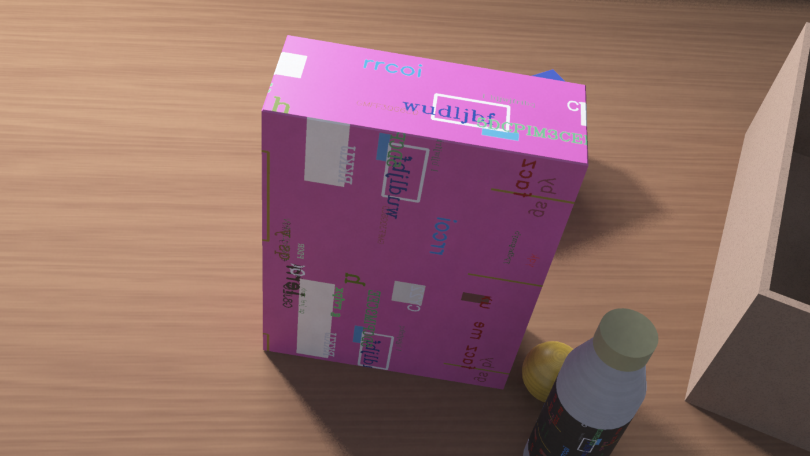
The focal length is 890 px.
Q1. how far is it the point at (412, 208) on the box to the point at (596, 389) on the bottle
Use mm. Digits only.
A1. 134

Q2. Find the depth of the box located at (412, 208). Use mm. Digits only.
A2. 466

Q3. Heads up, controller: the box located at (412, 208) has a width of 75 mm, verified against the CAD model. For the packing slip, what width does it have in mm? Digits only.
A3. 75

